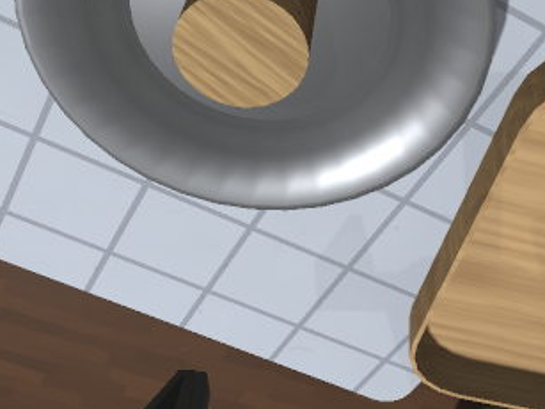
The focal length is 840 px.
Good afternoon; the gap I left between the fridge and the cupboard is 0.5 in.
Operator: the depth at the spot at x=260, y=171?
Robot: approximately 14 in
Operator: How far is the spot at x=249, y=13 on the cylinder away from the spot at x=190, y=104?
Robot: approximately 3.9 in
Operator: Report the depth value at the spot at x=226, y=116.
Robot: approximately 13.7 in
